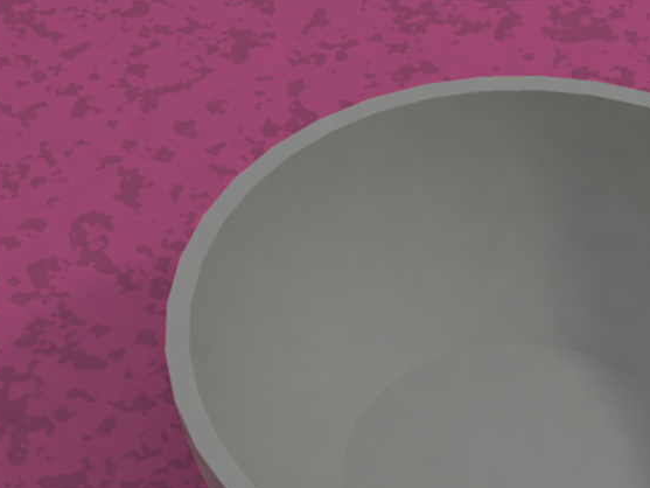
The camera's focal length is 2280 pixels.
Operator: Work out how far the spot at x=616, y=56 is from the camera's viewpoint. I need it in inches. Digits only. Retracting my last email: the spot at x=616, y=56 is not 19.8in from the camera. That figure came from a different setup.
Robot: 15
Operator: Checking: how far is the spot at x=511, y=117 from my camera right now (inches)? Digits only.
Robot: 12.8
